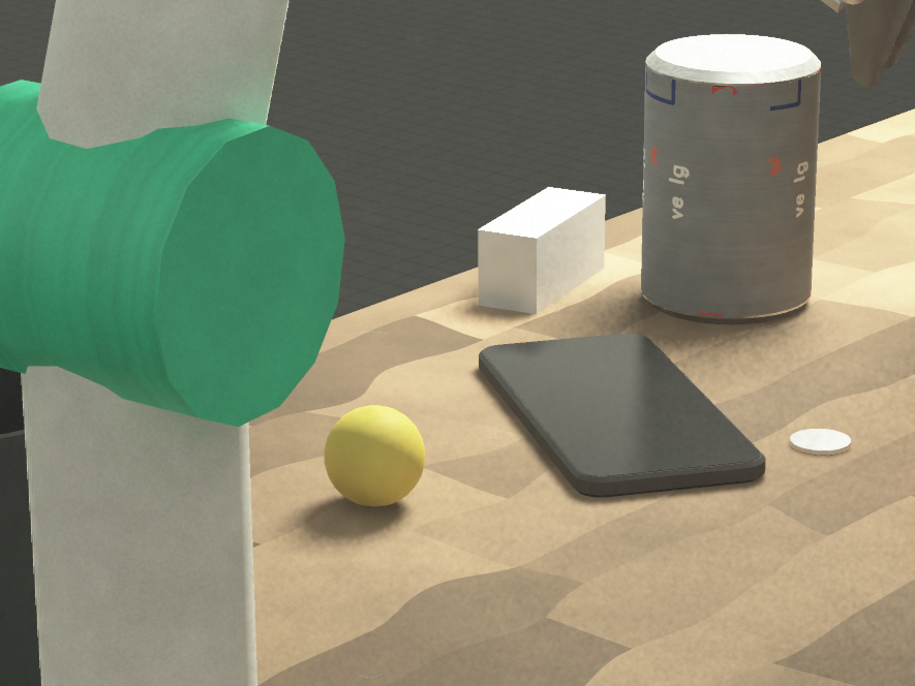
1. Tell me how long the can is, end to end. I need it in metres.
0.125 m
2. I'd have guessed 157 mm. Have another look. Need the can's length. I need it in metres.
0.125 m
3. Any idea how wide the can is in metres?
0.073 m
